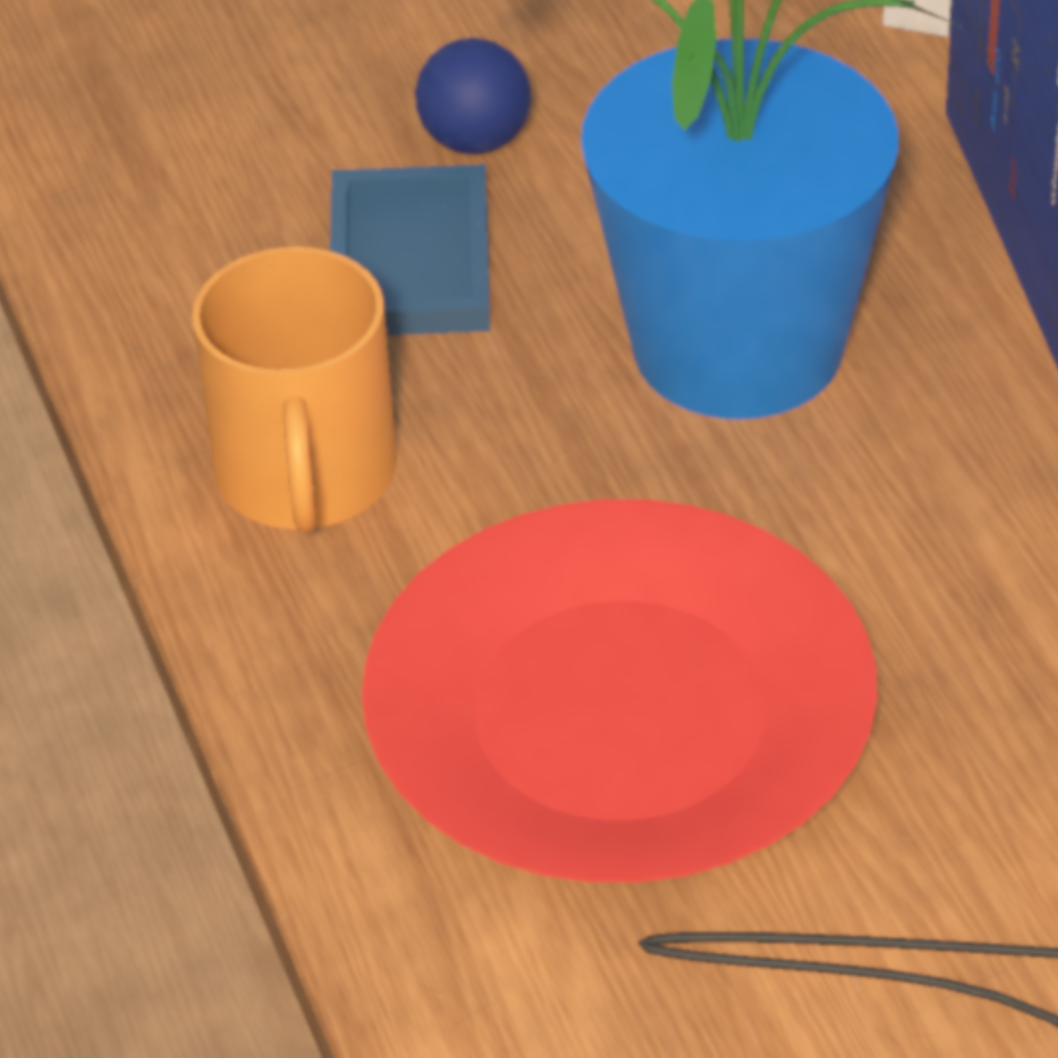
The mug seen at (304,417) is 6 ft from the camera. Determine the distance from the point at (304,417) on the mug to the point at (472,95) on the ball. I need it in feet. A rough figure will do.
Approximately 1 ft
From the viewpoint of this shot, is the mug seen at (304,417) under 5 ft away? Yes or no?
No
